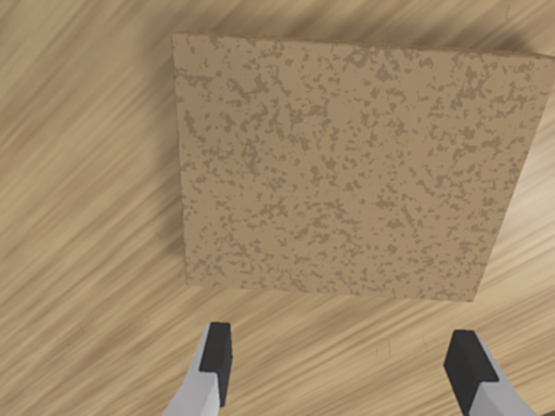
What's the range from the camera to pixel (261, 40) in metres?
0.174
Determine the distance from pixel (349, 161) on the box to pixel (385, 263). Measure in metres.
0.067
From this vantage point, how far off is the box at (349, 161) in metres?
0.199
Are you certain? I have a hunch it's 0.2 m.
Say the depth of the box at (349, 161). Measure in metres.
0.199
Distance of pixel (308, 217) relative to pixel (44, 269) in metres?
0.18
